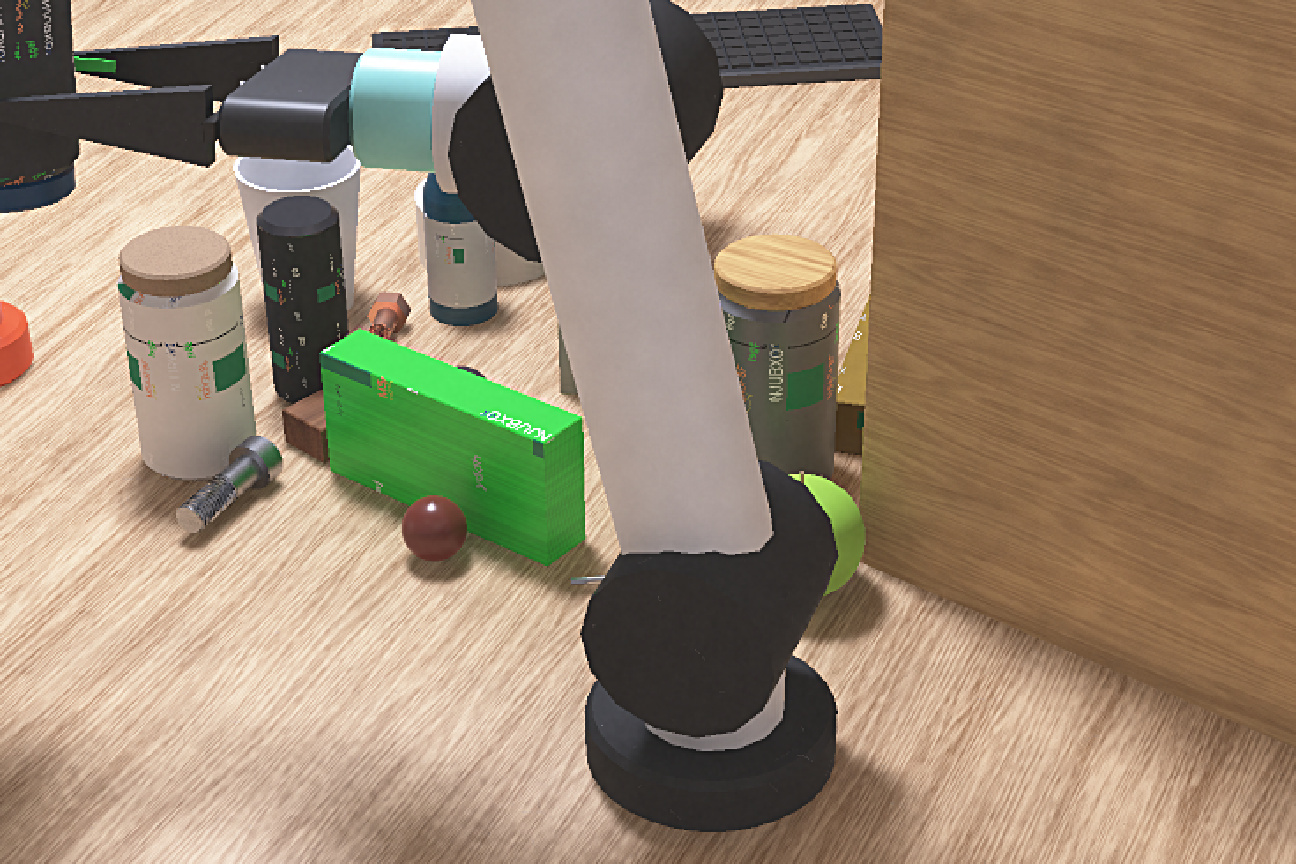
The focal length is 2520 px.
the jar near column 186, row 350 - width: 0.07 m
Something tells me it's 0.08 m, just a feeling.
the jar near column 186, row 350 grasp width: 0.07 m
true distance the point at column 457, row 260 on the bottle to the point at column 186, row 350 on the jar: 0.26 m
